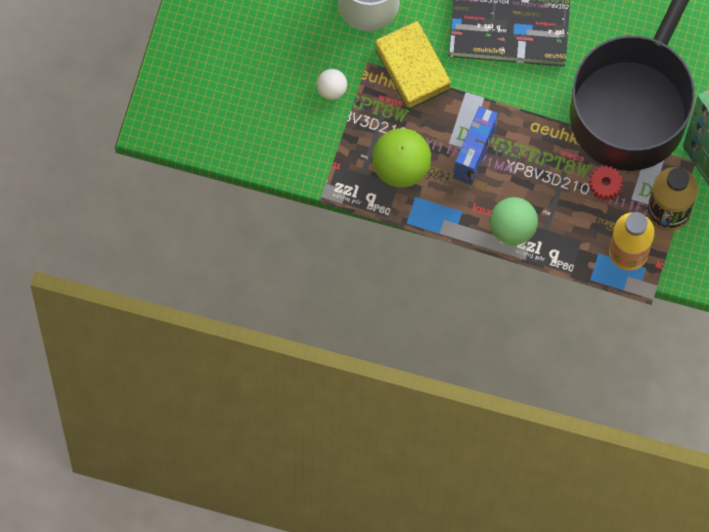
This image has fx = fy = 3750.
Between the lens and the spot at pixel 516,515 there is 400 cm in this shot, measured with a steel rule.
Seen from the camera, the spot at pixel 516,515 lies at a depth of 400 cm.
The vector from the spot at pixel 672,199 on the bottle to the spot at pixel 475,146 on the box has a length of 21 cm.
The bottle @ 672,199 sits 385 cm from the camera.
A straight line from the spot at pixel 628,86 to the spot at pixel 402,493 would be 50 cm long.
